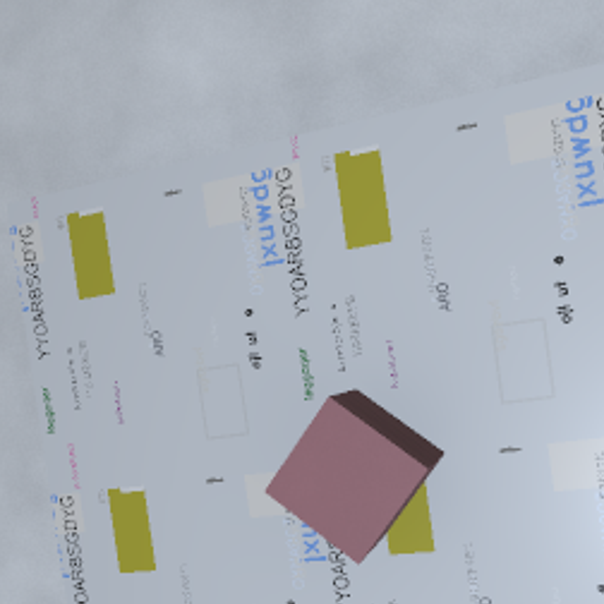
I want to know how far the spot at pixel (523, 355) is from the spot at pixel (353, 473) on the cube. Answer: I get 5.2 centimetres.
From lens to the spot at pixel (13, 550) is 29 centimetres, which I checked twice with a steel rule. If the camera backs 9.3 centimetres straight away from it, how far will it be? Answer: That comes to 38.3 centimetres.
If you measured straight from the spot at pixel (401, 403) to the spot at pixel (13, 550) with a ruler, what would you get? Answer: 15.5 centimetres
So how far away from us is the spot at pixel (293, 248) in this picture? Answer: The camera is 22.9 centimetres from the spot at pixel (293, 248).
